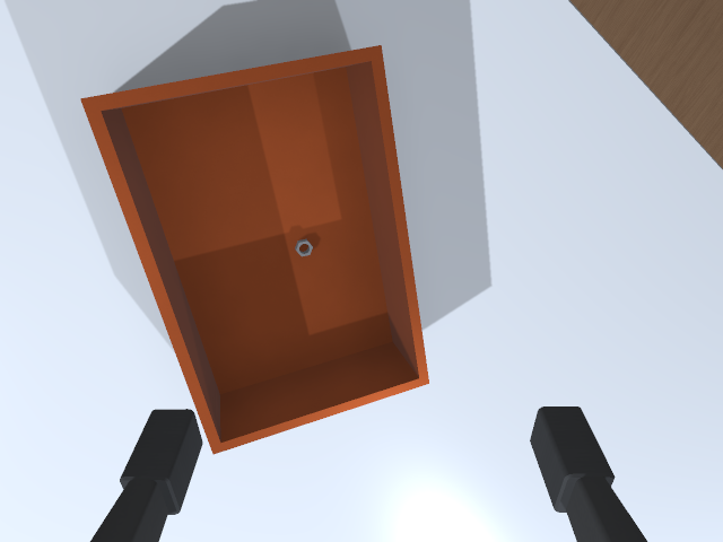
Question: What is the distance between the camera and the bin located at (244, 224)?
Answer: Maybe 30.1 cm.

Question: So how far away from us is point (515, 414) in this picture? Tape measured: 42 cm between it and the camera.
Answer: The stated value is 42 cm.

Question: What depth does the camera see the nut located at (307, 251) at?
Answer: The camera is 31.3 cm from the nut located at (307, 251).

